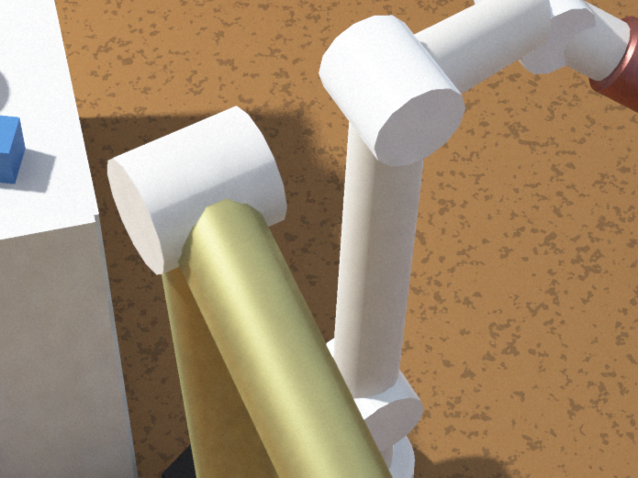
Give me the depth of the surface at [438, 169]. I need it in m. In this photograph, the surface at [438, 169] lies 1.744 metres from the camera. 1.744 metres
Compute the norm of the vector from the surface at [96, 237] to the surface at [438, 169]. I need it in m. 0.541 metres
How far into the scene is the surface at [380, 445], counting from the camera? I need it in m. 1.443 metres
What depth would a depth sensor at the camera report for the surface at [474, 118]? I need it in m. 1.781 metres
